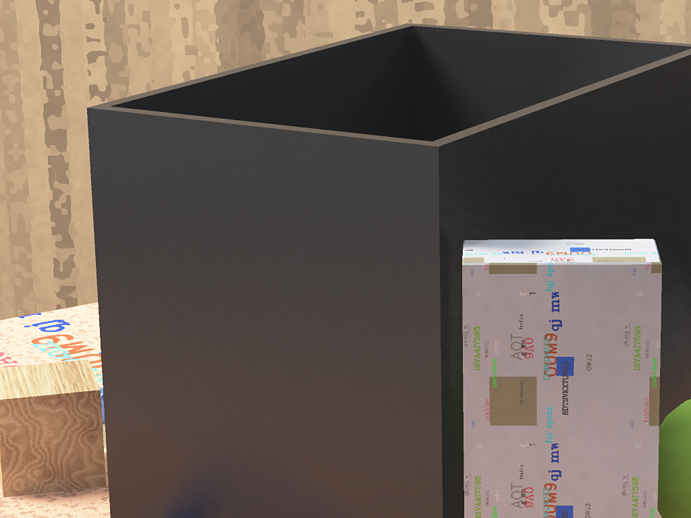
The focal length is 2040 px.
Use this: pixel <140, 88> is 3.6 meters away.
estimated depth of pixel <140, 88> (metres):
3.6
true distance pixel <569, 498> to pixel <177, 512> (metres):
0.224
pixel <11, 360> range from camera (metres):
1.313
